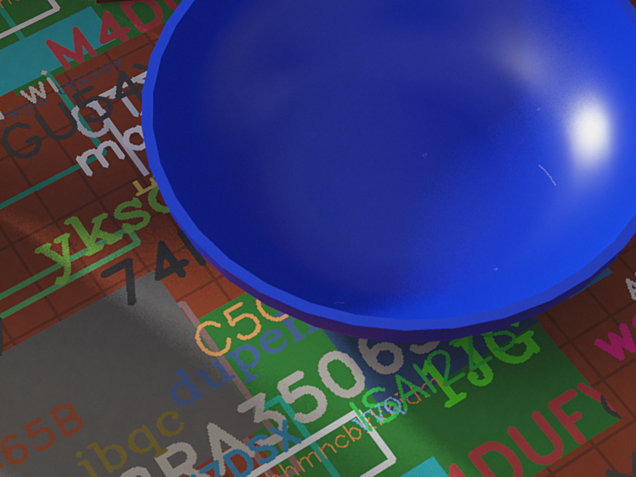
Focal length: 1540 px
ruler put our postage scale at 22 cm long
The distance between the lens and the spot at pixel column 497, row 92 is 46 cm.
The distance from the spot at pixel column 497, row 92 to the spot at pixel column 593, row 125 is 3 cm.
